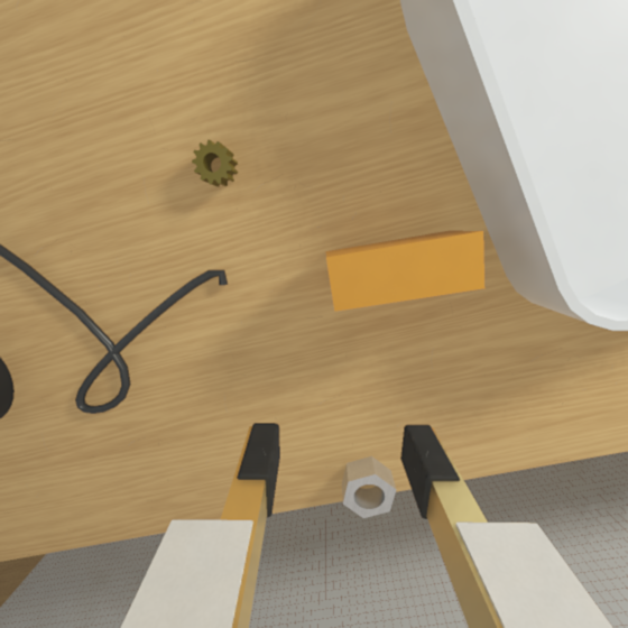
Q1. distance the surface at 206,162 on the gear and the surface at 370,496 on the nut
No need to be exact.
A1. 11 inches.

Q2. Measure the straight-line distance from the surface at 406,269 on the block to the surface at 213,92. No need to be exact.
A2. 6 inches.

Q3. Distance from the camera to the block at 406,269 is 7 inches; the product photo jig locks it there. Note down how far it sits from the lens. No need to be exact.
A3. 7 inches.

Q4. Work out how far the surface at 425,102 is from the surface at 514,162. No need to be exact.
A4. 3 inches.

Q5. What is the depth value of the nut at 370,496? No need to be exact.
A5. 11 inches.

